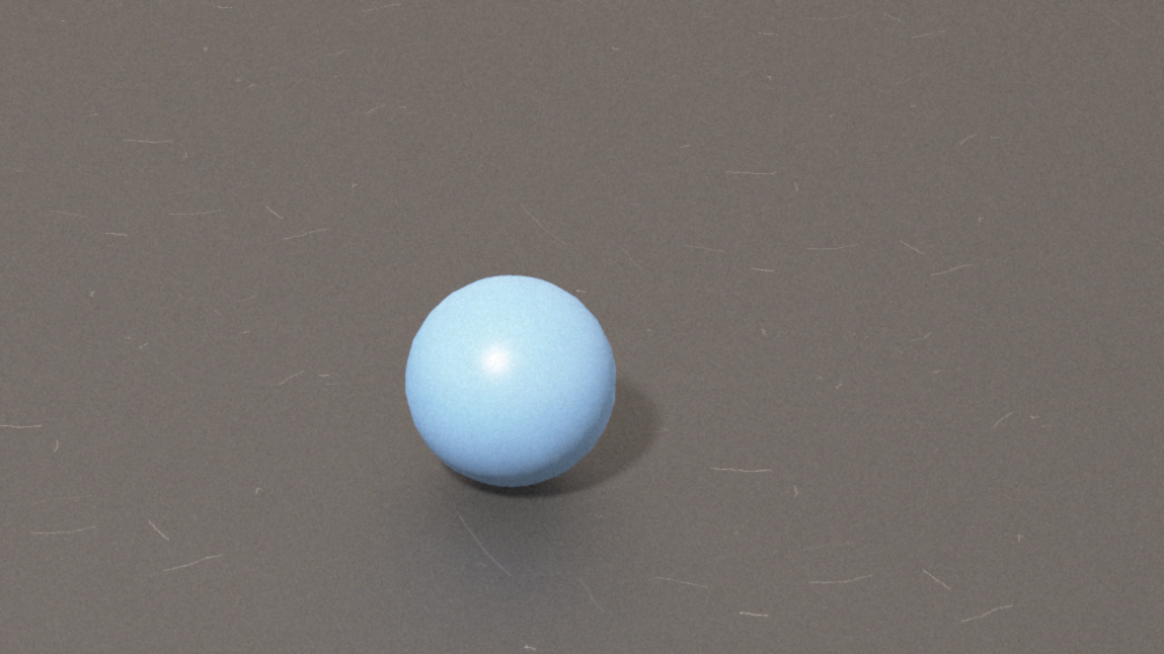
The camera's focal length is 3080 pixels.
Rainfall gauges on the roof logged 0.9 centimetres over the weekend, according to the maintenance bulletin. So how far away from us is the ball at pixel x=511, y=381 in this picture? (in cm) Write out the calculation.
Physical size ≈ 6.5 cm
Edge pixels: (406, 381), (615, 381)
Apparent size = 615 - 406 = 209 px
Depth = focal length · physical size / apparent size = 3080 · 6.5 / 209 = 95.8 cm
